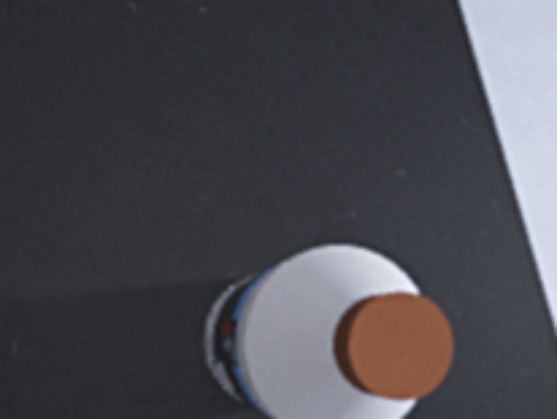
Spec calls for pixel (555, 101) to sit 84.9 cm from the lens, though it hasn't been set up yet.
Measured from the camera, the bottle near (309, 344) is 17.9 cm away.
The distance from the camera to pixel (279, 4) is 34.5 cm.
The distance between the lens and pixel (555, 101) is 126.2 cm.
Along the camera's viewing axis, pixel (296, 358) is 18.2 cm out.
